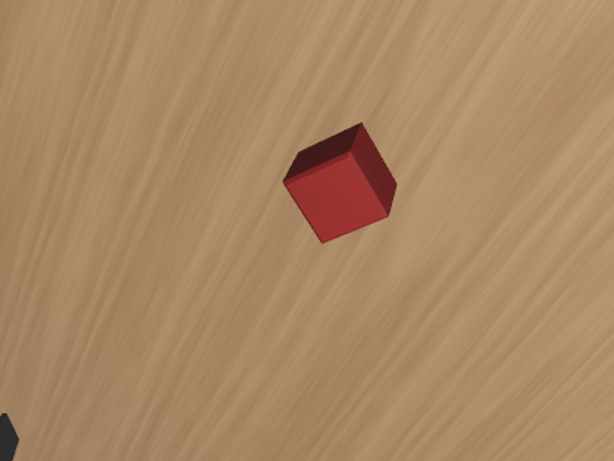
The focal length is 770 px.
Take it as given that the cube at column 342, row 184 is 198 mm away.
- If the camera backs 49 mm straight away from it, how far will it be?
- 247 mm
